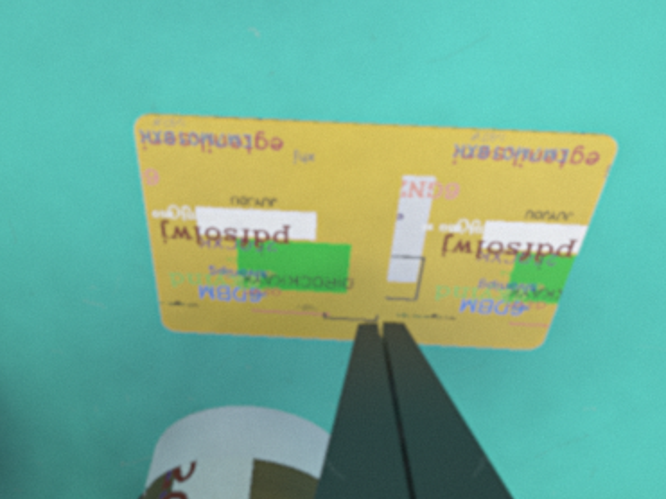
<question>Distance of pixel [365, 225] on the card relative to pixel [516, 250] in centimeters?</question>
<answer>~3.1 cm</answer>
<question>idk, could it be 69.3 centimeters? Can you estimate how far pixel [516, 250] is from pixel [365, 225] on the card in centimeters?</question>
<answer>~3.1 cm</answer>
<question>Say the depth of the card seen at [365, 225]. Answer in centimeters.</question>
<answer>~12.5 cm</answer>
